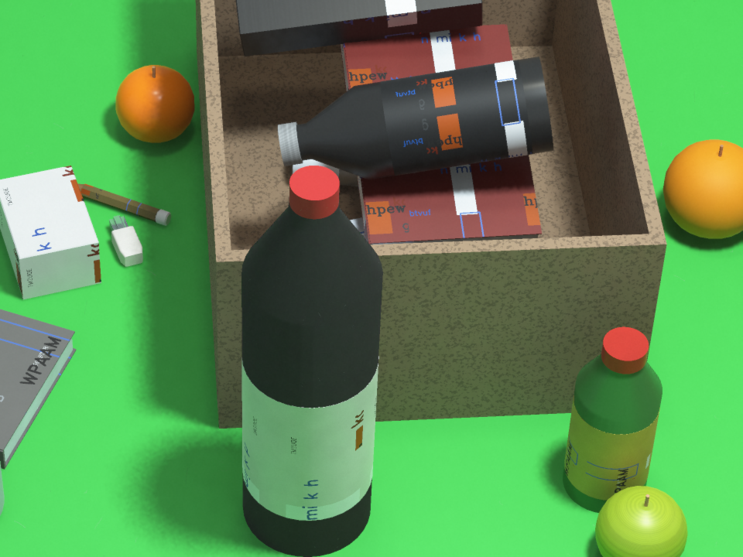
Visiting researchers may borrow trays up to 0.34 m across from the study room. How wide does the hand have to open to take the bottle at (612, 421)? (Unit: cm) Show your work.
Distance ≈ 171.2 cm
Endpoints: (571, 413), (656, 427)
Size in the image = √((656 − 571)² + (427 − 413)²) = 86 px
Focal length ≈ 2560 px
Actual size = distance × size in the image / focal length = 171.2 × 86 / 2560 = 5.8 cm
